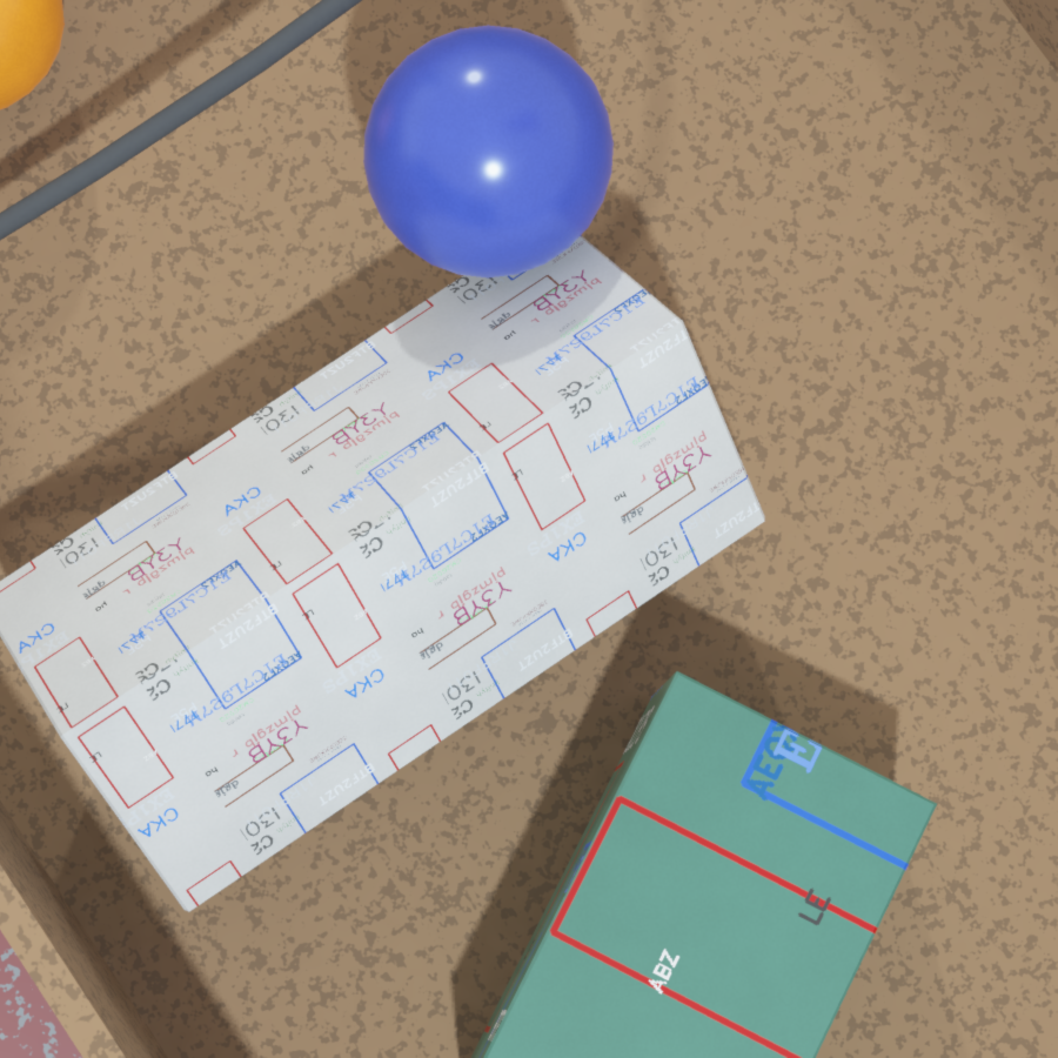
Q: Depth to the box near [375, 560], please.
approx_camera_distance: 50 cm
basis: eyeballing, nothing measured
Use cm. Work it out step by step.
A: Actual size ≈ 19.1 cm
Endpoints: (76, 758), (692, 347)
Size in the image = √((692 - 76)² + (758 - 347)²) = 741 px
Focal length ≈ 2680 px
Distance from the camera = focal length · actual size / size in the image = 2680 · 19.1 / 741 = 69.1 cm
